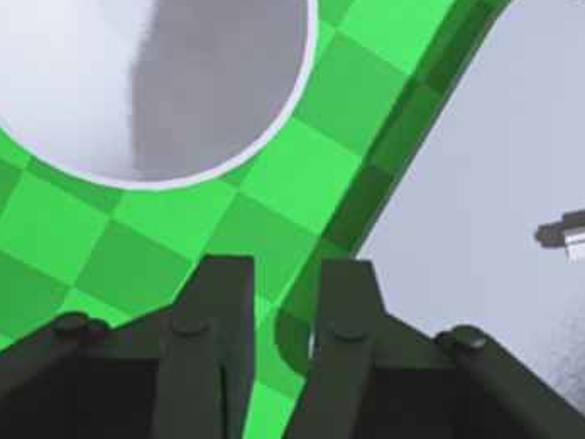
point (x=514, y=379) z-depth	4 inches.
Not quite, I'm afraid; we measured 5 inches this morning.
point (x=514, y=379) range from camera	5 inches.
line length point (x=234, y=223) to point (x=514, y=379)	15 inches.
